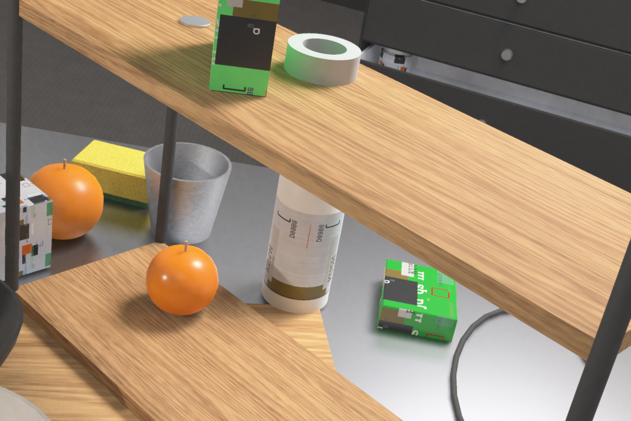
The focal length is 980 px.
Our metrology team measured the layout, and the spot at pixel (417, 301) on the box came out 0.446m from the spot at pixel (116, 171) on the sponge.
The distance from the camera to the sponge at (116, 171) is 1.315m.
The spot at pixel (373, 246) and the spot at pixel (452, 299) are 0.185m apart.
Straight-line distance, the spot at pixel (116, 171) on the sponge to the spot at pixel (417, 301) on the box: 0.446m.
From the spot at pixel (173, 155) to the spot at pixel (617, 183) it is 1.979m.
